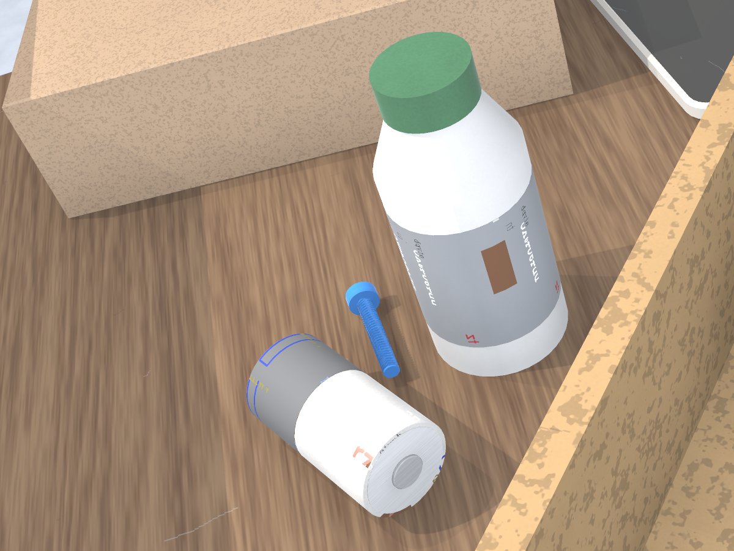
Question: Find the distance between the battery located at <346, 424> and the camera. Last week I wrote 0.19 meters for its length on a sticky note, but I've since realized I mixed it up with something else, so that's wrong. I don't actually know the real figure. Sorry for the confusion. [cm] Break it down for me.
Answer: Physical span ≈ 6.8 cm
Edge pixels: (264, 352), (428, 489)
Apparent span = sqrt((428 - 264)^2 + (489 - 352)^2) = 214 px
Focal length ≈ 1270 px
Depth = focal length * physical span / apparent span = 1270 * 6.8 / 214 = 40.4 cm
